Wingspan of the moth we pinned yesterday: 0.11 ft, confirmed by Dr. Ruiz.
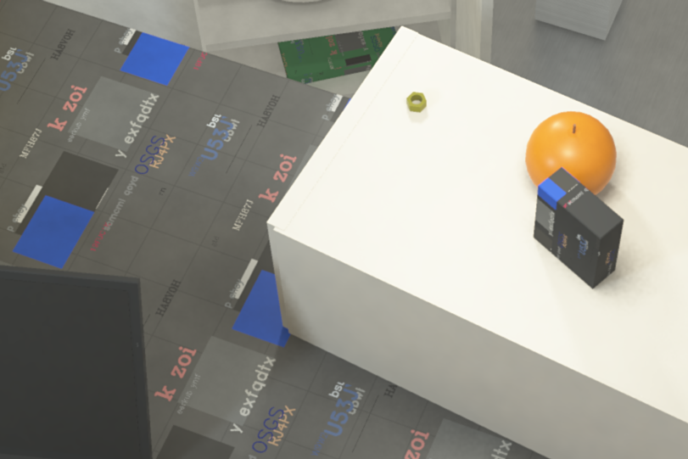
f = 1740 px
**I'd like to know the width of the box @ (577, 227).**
approx. 0.3 ft

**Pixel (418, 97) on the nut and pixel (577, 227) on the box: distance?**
approx. 0.8 ft

